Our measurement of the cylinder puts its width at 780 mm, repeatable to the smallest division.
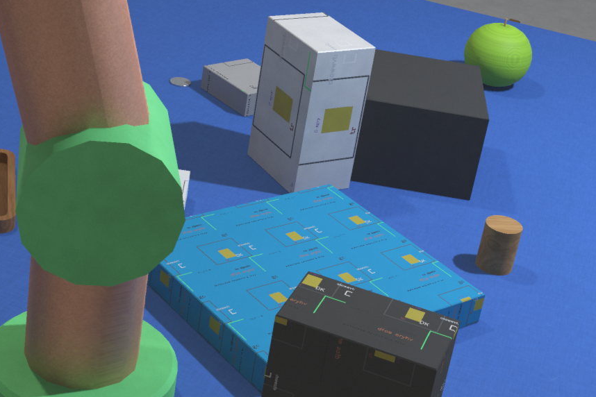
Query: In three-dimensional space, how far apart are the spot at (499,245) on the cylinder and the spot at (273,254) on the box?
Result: 219 mm
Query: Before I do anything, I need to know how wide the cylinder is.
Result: 780 mm can't be right. It looks like about 33 mm.
